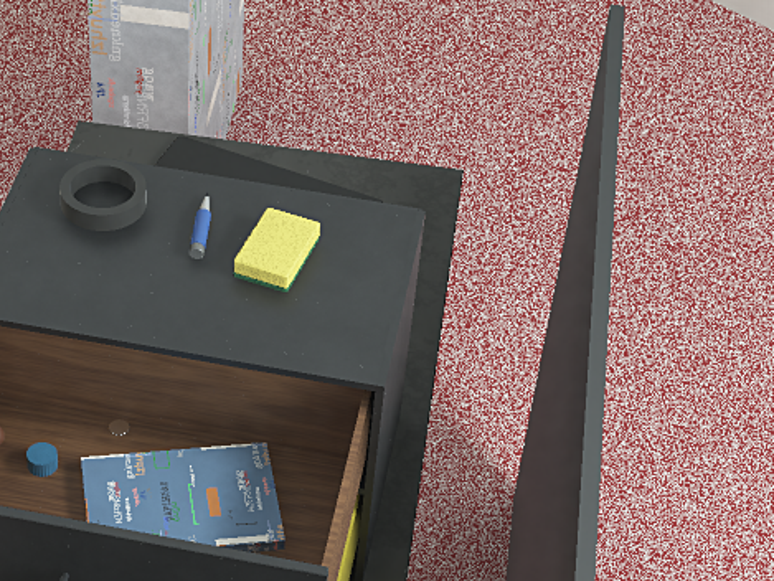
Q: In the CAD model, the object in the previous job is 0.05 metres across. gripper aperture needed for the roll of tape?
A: 0.1 metres
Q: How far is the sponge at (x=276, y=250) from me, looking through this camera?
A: 2.15 metres
